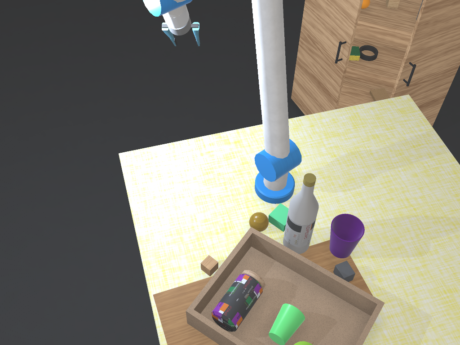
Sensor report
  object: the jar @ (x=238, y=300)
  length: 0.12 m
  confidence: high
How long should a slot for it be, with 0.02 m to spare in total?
0.14 m

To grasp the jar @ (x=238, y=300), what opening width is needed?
Approx. 0.06 m

